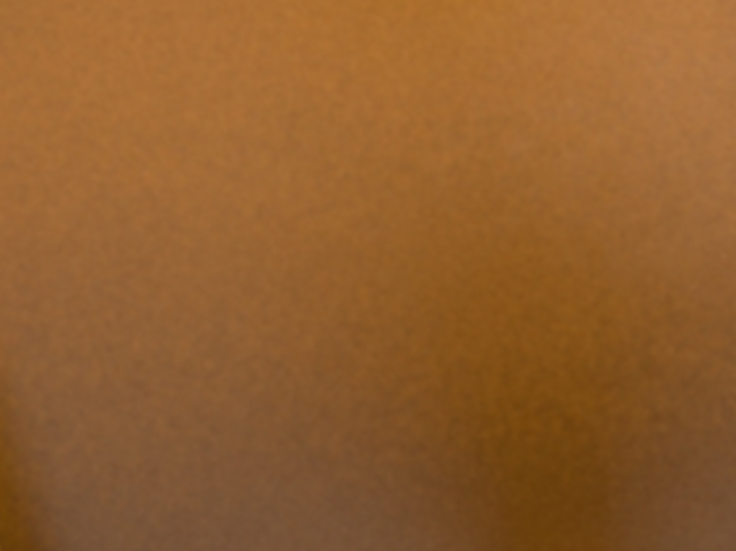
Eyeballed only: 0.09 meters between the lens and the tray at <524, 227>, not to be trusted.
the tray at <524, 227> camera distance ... 0.11 meters
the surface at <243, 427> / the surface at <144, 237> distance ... 0.02 meters
